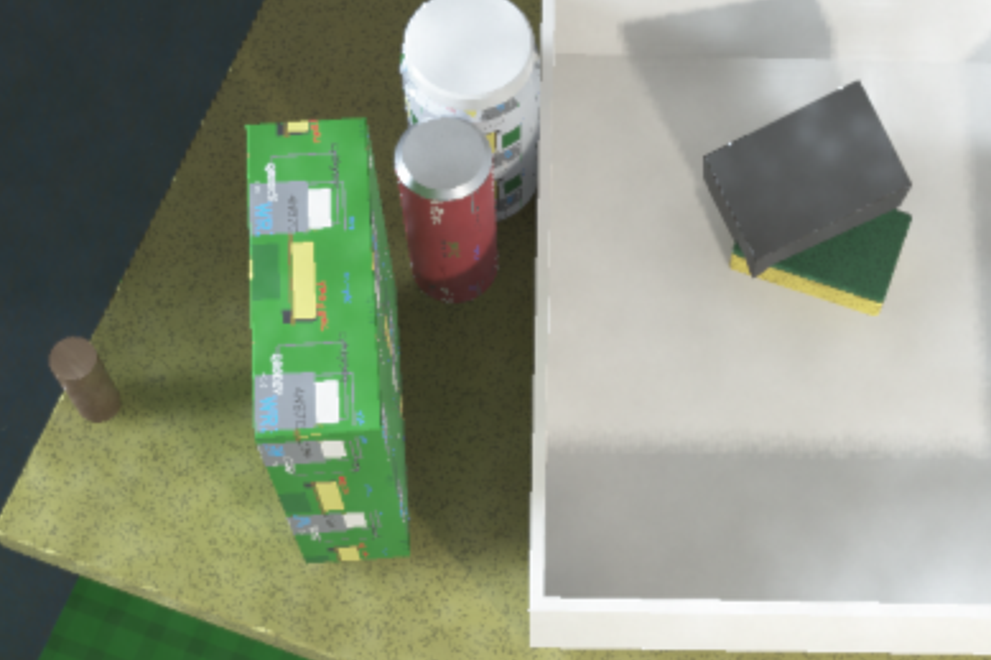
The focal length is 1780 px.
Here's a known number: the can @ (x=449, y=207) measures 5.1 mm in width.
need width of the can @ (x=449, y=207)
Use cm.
That 5.1 mm doesn't fit this picture. I'd estimate 5.1 centimeters.

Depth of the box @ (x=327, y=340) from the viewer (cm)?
86 centimeters

